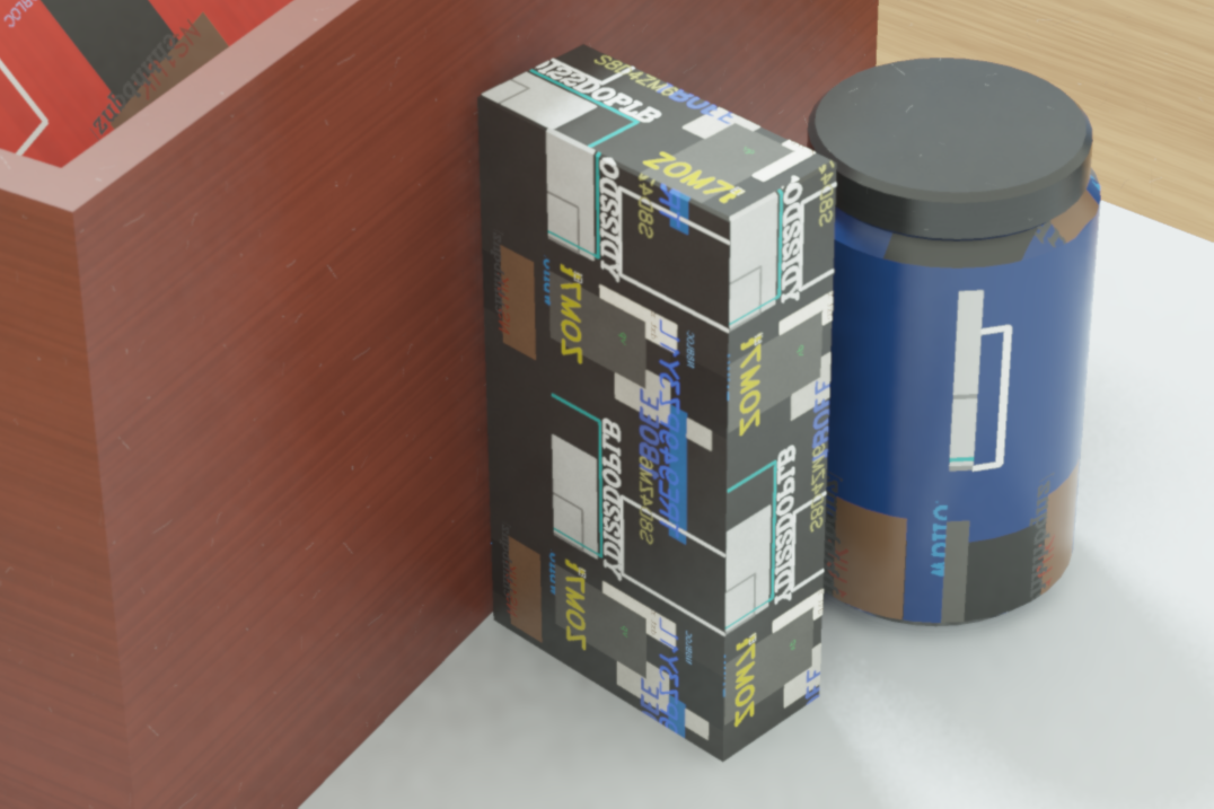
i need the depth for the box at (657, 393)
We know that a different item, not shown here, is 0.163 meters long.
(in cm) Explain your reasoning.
Actual span: about 17.9 cm
Endpoints: (656, 79), (656, 721)
Apparent span = 721 - 79 = 642 px
Focal length: about 3570 px
Depth = focal length * actual span / apparent span = 3570 * 17.9 / 642 = 99.5 cm
